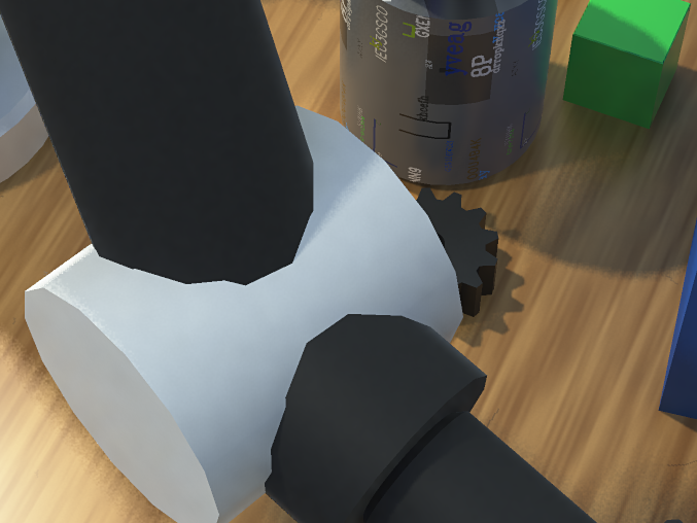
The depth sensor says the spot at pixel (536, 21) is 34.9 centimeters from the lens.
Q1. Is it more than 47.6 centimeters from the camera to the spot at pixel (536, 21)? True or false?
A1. false

